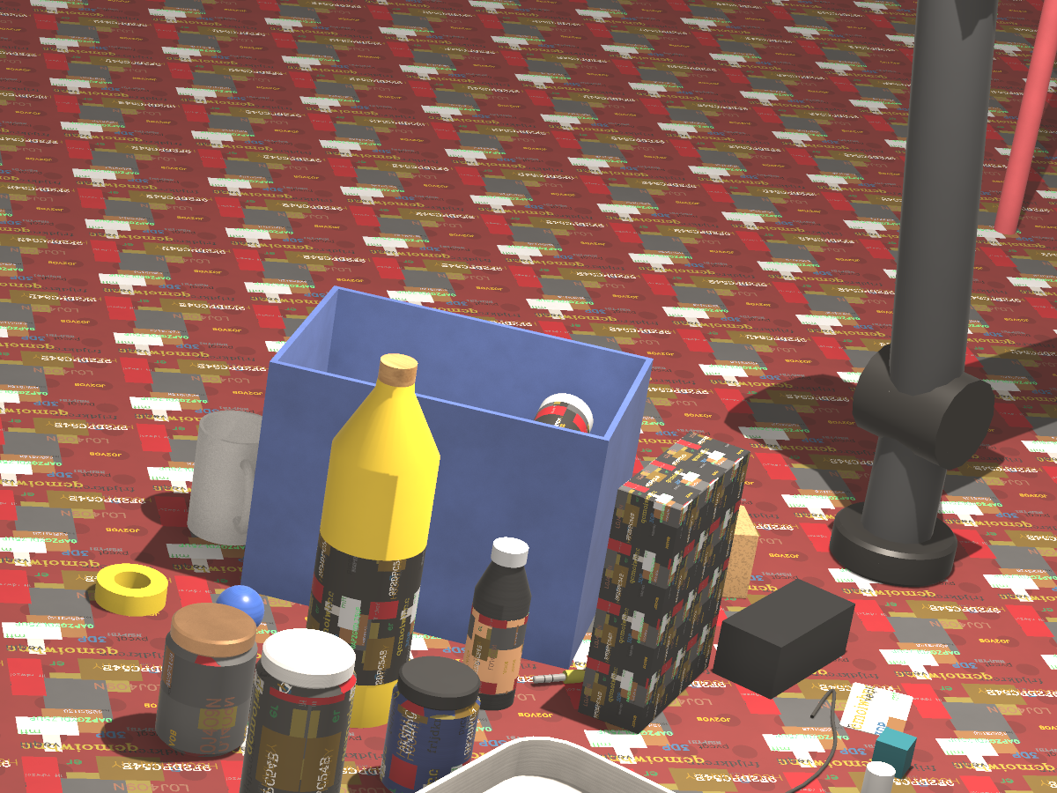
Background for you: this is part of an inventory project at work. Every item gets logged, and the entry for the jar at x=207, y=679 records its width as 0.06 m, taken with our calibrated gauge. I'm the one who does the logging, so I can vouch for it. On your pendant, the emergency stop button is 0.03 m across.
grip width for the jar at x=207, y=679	0.06 m
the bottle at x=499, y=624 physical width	0.04 m
